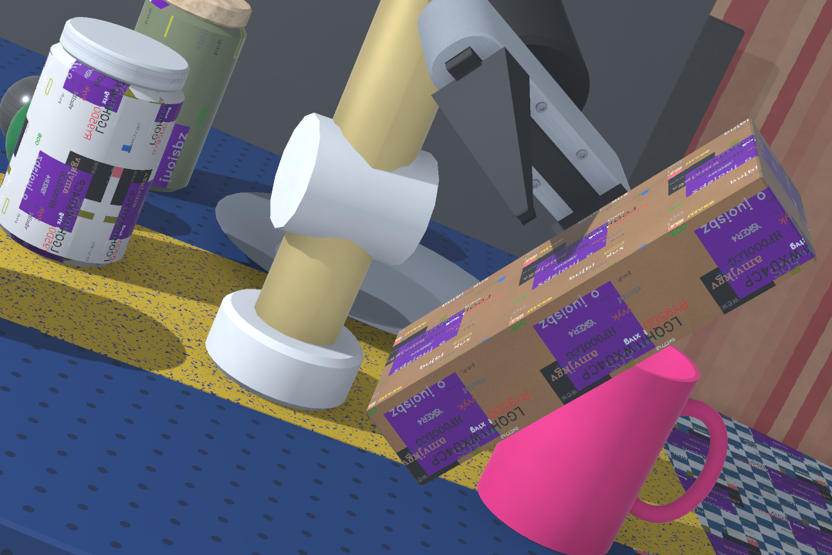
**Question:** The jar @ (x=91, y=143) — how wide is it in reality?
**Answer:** Approx. 3.3 inches.

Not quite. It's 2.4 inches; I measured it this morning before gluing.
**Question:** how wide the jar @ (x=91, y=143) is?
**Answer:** 2.4 inches.

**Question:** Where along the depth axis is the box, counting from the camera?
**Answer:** Approx. 17.1 inches.

